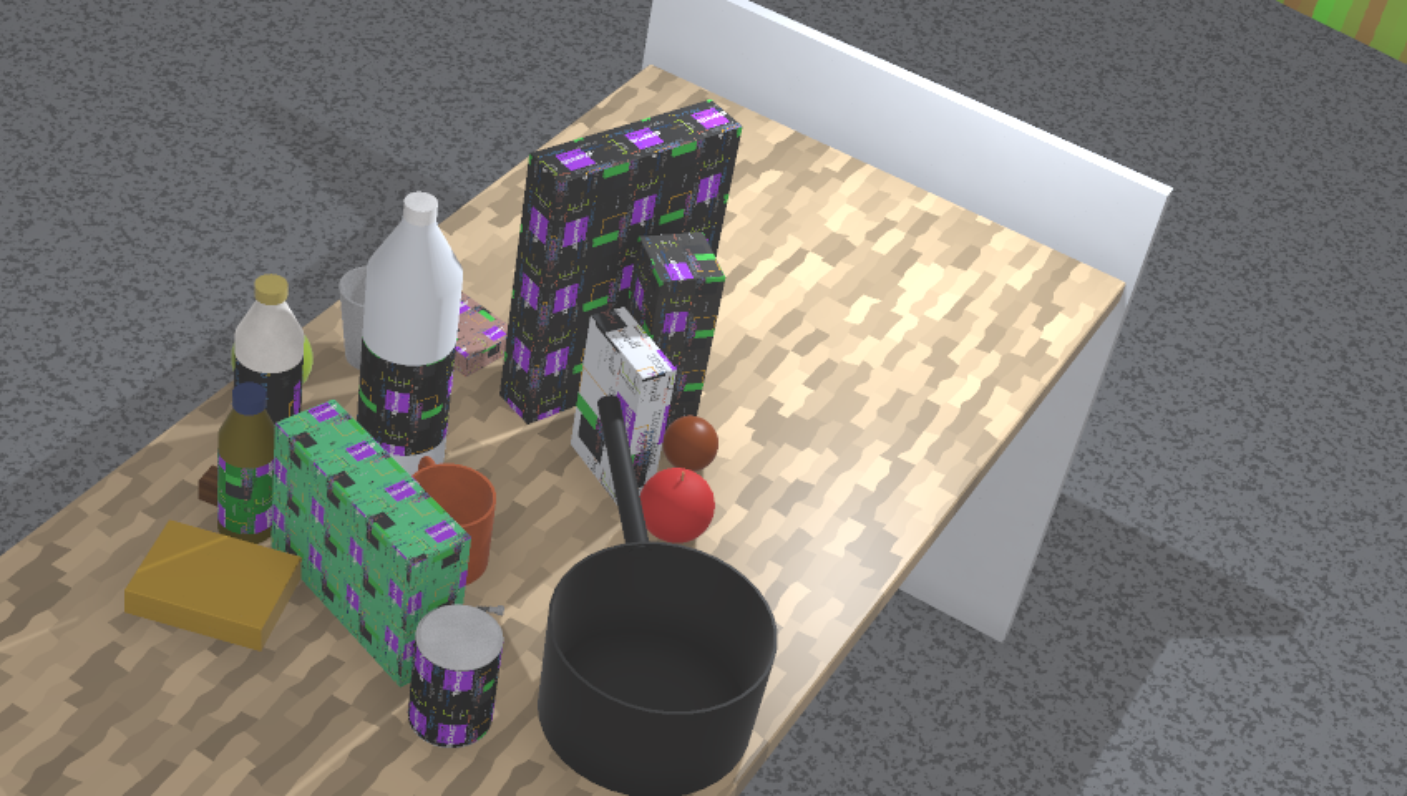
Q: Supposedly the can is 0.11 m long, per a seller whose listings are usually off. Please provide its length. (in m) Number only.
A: 0.13
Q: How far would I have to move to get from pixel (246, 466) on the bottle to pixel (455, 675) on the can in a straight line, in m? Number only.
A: 0.3
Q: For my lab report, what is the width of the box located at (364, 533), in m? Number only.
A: 0.22
